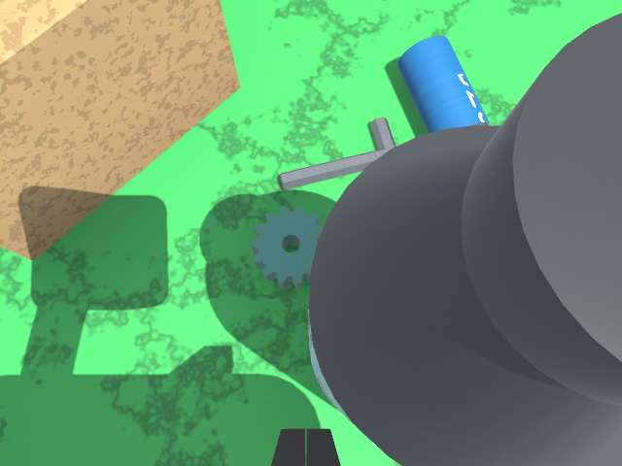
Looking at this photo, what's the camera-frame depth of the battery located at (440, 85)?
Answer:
190 millimeters
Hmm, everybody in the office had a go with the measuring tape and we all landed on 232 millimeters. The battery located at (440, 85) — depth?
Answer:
232 millimeters
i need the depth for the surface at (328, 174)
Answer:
241 millimeters
